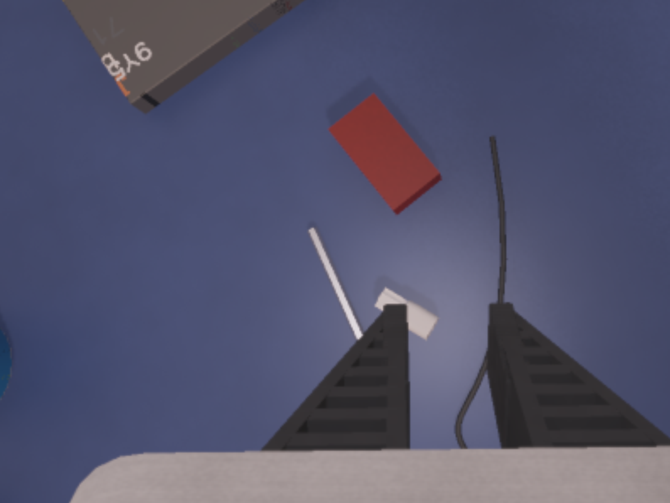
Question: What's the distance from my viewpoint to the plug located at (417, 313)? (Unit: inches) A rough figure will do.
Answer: About 18 in

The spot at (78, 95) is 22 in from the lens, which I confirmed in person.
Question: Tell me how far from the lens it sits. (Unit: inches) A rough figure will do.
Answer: 22 in

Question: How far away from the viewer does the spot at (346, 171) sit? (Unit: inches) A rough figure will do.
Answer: About 20 in

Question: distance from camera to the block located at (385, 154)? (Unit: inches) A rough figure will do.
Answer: About 20 in

